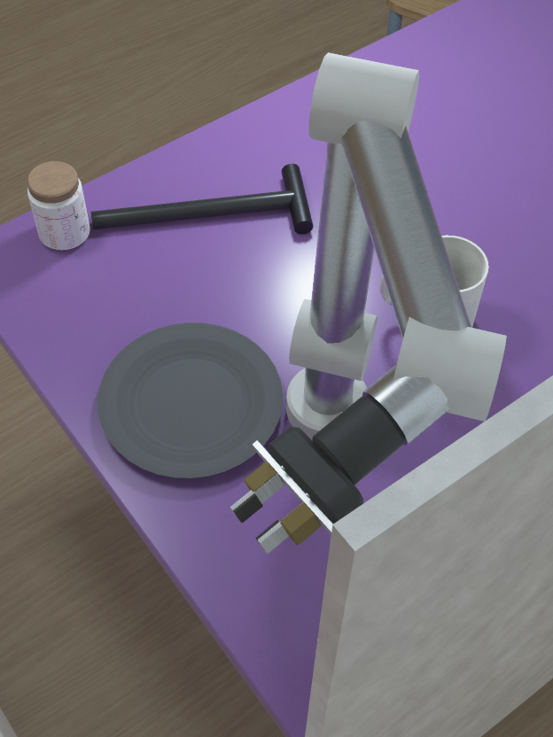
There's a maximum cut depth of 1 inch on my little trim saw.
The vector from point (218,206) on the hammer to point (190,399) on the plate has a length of 12 inches.
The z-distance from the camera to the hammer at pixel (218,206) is 56.3 inches.
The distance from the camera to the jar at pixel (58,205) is 52.7 inches.
